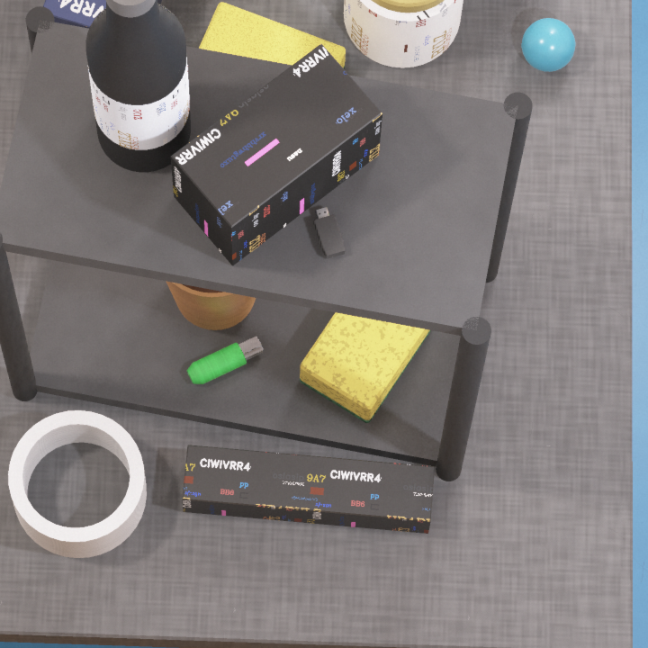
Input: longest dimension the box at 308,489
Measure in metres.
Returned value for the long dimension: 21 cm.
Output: 0.21 m
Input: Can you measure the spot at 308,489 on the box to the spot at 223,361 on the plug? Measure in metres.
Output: 0.14 m
